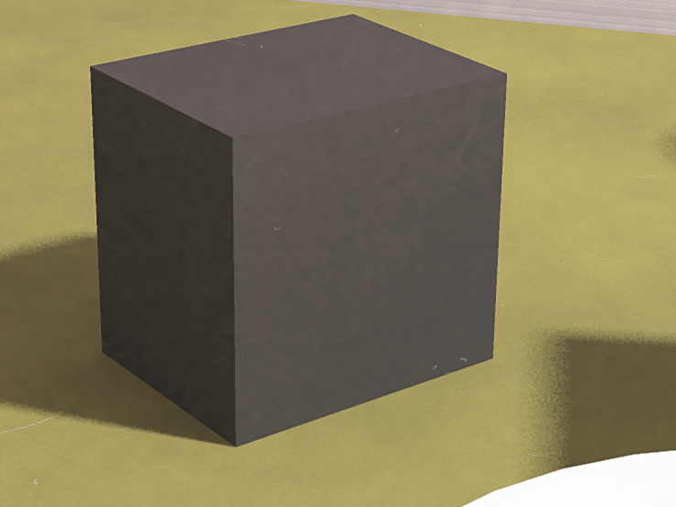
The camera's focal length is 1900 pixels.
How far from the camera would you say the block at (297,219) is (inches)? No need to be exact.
Around 14 in.

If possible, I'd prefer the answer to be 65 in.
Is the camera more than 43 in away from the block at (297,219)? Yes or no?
No

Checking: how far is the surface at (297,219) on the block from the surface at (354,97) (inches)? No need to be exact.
1 in or so.

